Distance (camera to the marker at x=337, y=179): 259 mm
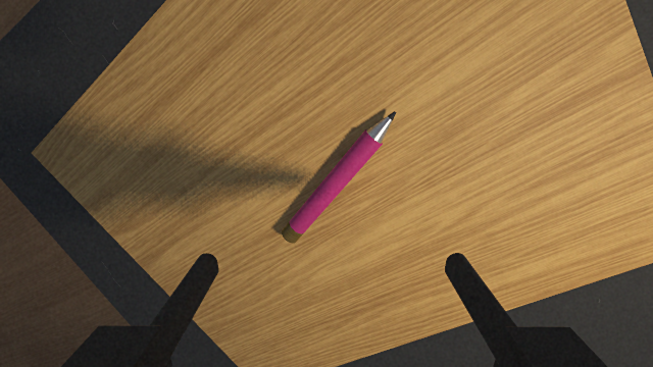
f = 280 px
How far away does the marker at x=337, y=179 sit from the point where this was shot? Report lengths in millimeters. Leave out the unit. 259
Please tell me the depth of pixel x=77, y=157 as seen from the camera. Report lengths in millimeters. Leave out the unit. 321
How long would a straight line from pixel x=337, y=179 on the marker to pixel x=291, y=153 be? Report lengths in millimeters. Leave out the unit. 56
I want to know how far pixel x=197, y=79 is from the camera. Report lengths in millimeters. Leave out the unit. 266
